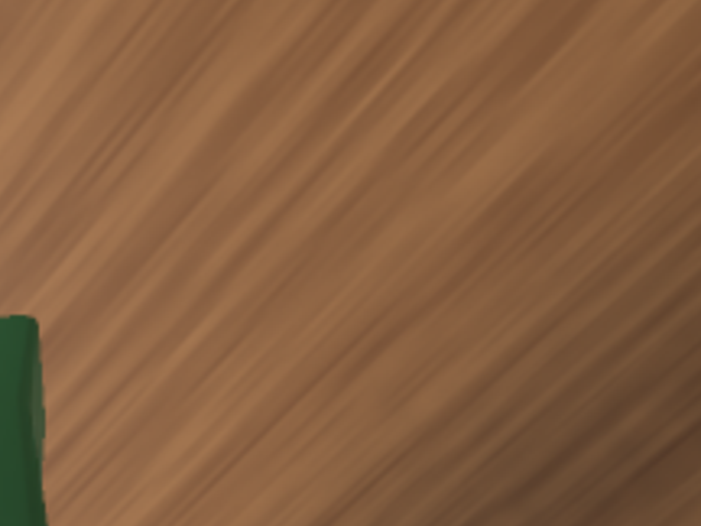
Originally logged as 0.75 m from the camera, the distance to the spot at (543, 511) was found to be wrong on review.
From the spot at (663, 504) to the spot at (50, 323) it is 0.159 m.
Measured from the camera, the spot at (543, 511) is 0.261 m away.
